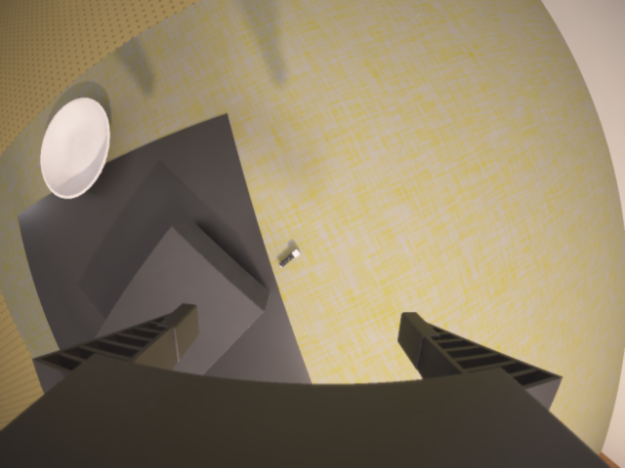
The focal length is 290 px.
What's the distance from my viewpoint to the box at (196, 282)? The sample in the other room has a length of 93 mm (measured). Approximately 233 mm
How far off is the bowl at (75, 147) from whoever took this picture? Approximately 263 mm
